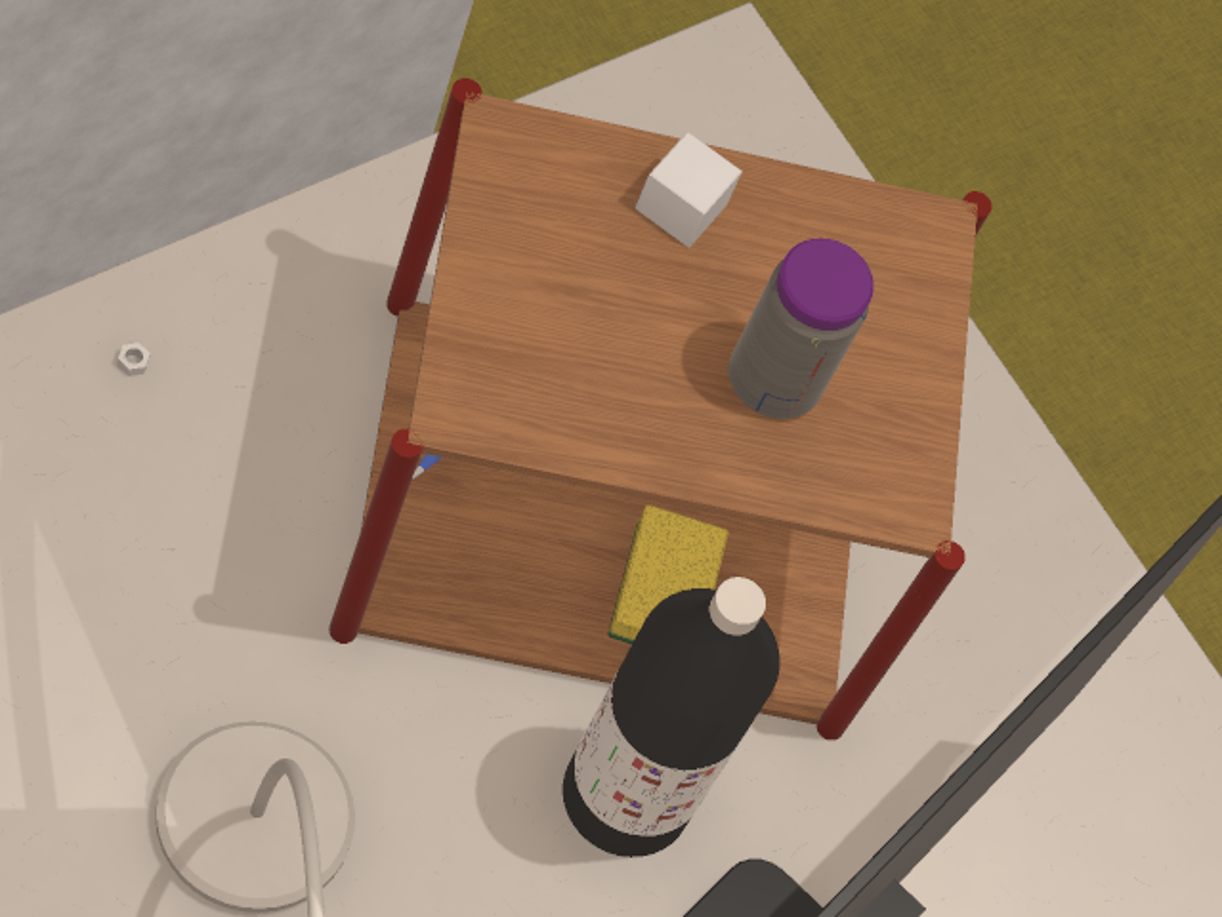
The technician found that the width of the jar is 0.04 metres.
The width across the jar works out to 0.04 metres.
